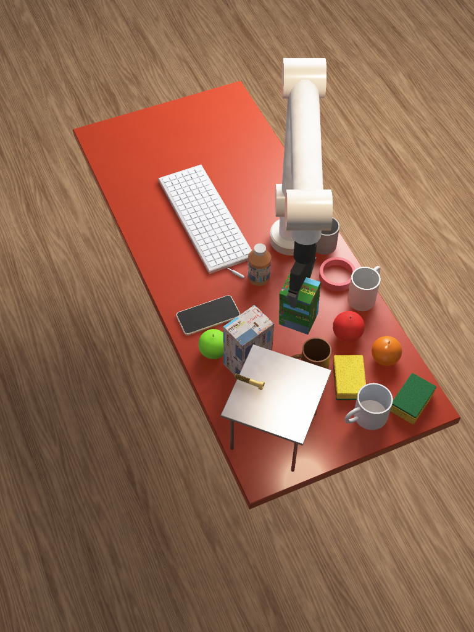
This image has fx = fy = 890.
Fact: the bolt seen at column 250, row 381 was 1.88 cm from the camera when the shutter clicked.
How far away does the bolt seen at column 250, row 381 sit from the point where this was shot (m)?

About 1.88 meters, going by the photo. Is 1.88 cm a typo?

